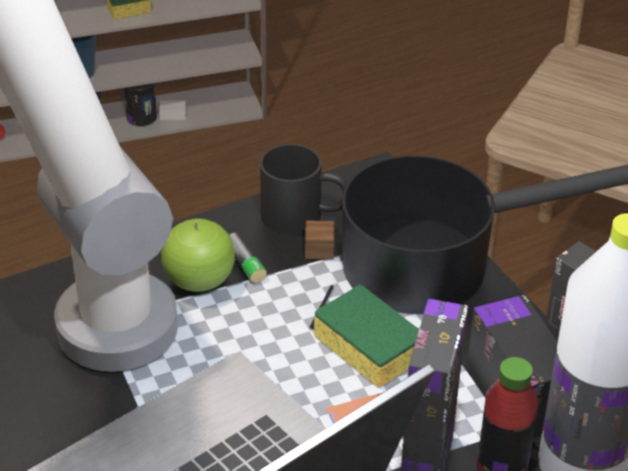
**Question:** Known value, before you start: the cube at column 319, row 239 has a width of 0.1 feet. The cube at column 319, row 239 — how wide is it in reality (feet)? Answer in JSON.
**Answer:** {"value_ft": 0.1}

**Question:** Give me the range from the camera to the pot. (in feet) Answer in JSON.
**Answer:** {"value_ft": 5.4}

